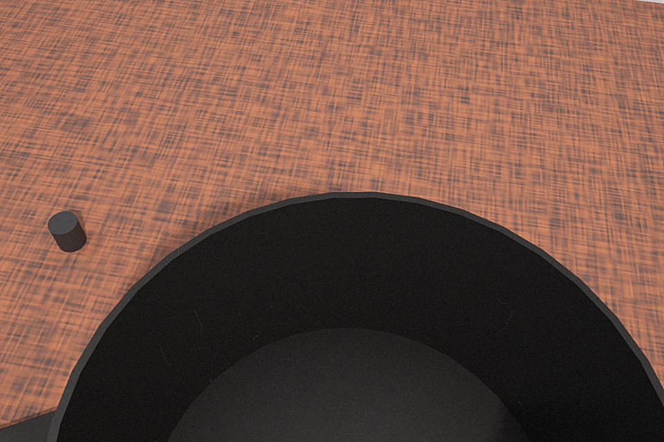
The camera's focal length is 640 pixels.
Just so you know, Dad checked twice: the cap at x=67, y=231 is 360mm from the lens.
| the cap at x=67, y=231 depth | 360mm |
